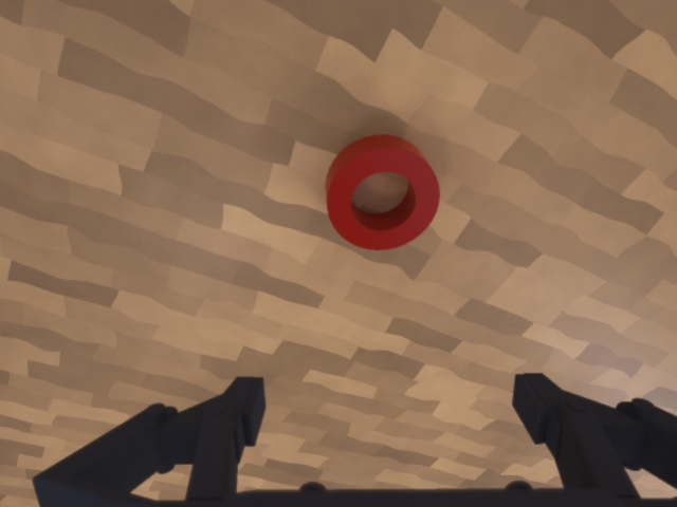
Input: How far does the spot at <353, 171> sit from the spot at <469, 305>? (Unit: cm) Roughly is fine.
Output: 13
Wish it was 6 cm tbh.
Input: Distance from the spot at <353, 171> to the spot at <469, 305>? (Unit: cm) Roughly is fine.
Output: 13
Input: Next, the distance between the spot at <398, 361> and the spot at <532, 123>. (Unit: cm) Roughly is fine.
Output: 17
